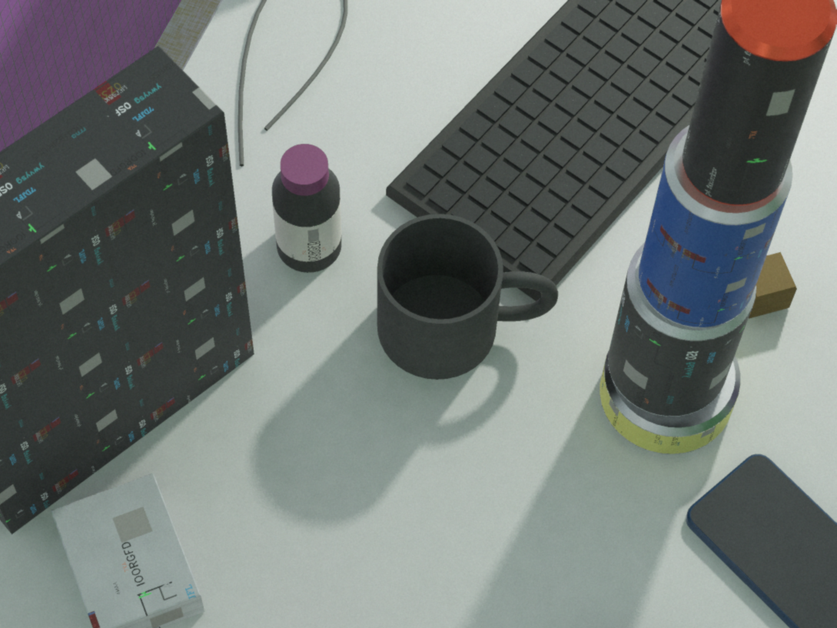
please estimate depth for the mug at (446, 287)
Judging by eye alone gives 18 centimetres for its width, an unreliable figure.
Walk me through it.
True size ≈ 9.8 cm
Edges: (379, 340), (498, 250)
Size in pixels = sqrt((498 - 379)^2 + (340 - 250)^2) = 149 px
Focal length ≈ 1940 px
Depth = focal length * true size / size in pixels = 1940 * 9.8 / 149 = 127.6 cm
